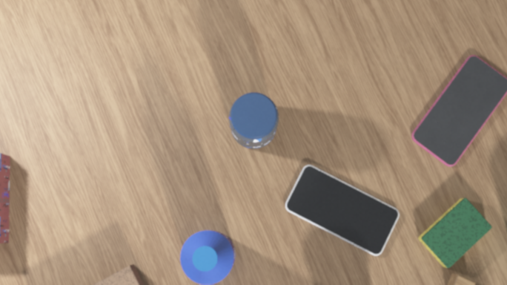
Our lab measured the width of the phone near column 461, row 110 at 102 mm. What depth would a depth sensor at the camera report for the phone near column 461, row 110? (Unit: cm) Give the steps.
Physical size = 10.2 cm (given)
Opposite edges: (440, 95), (482, 126)
Size in the image = √((482 - 440)² + (126 - 95)²) = 52 px
Focal length ≈ 830 px
Depth = focal length × physical size / size in the image = 830 × 10.2 / 52 = 162.8 cm
